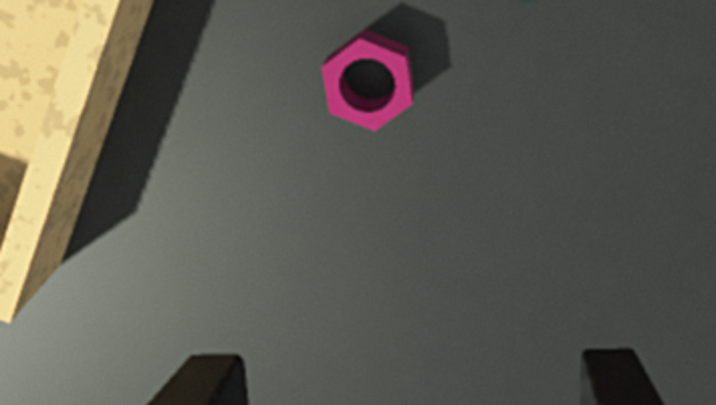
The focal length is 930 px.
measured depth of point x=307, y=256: 203 mm
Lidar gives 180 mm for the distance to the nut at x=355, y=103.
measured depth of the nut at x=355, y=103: 180 mm
